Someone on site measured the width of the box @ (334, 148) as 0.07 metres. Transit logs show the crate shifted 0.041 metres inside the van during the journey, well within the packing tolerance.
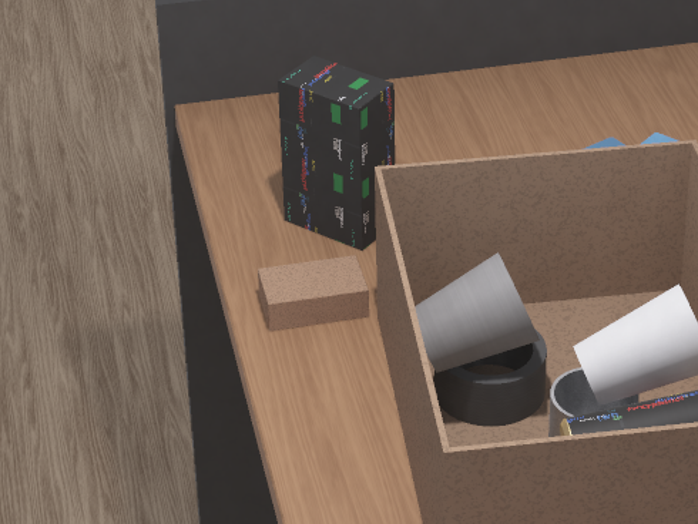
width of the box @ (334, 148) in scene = 0.07 metres
